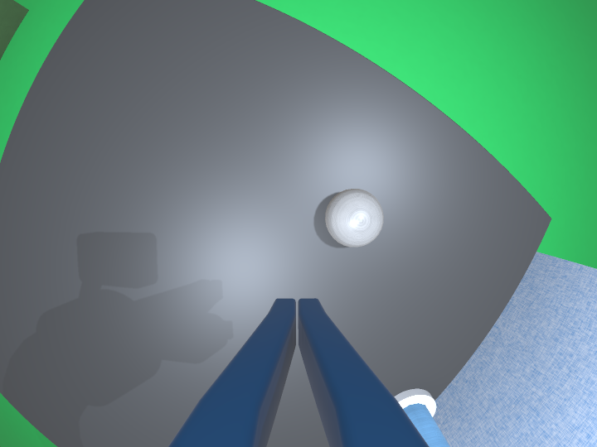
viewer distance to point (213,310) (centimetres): 37.7
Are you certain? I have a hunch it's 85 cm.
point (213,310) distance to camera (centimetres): 37.7
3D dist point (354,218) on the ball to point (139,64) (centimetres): 36.4
